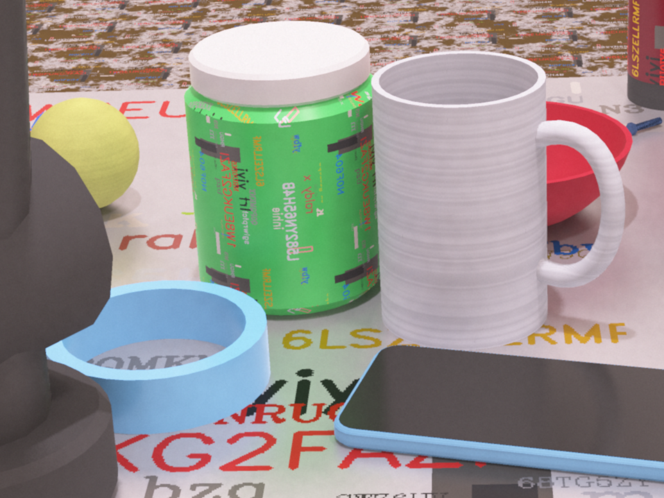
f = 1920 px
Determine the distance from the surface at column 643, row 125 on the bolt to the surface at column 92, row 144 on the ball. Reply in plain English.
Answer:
The distance is about 301 millimeters.
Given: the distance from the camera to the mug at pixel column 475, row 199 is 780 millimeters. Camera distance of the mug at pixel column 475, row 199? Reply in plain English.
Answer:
You said it's 780 millimeters.
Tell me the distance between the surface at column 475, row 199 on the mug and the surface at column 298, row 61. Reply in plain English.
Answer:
It comes to 100 millimeters.
